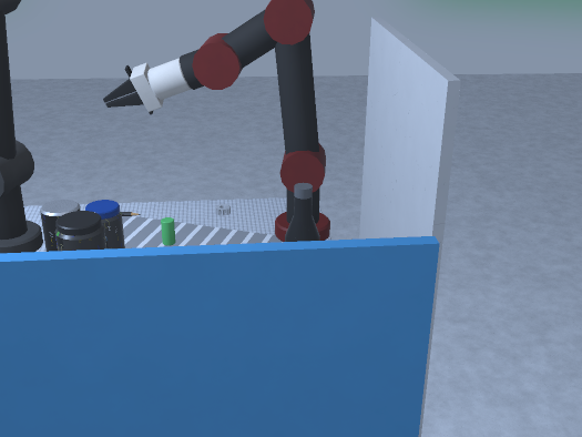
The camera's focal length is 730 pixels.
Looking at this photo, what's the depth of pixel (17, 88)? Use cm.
540.1
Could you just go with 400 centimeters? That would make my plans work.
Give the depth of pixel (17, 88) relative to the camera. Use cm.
540.1
